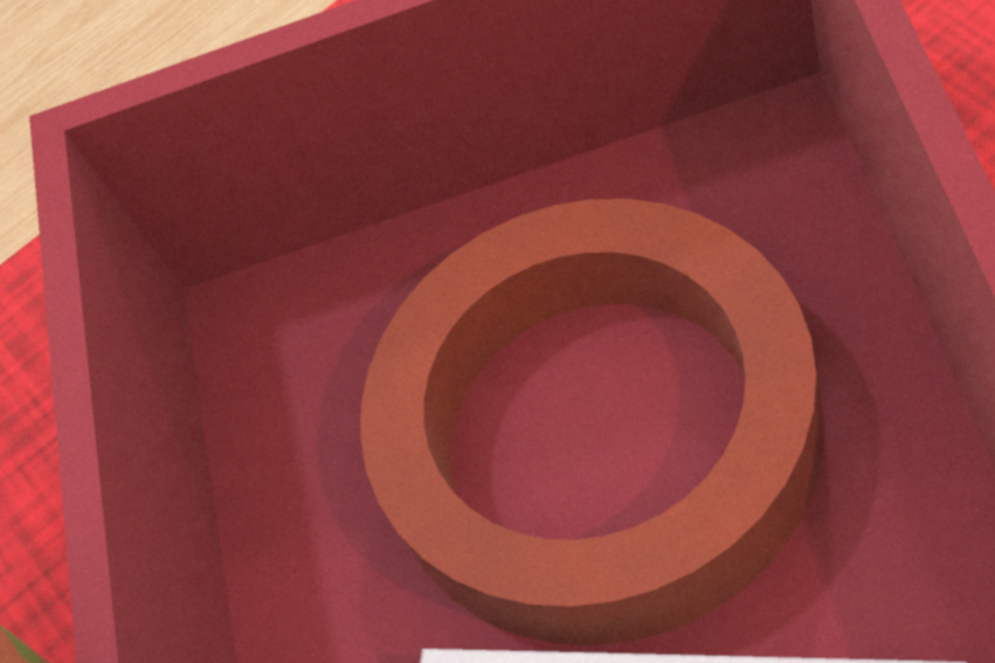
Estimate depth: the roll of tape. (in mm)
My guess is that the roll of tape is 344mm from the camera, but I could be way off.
About 418mm.

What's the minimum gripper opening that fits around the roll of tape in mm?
About 106mm.

